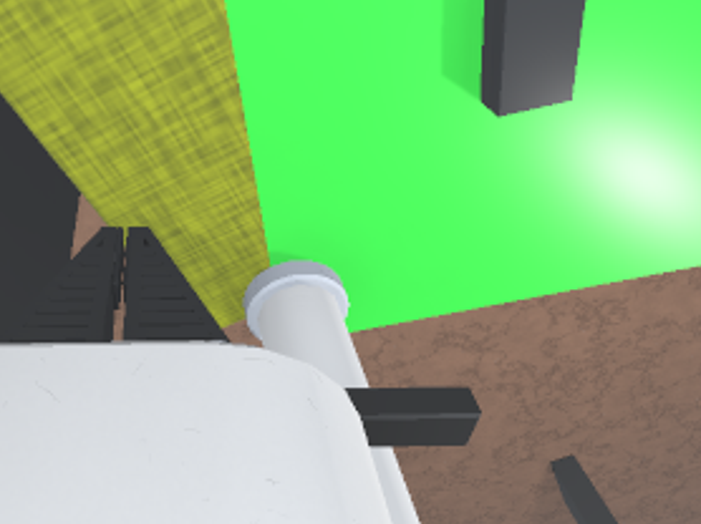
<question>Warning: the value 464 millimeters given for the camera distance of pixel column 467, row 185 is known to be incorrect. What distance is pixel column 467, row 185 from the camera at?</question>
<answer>518 millimeters</answer>
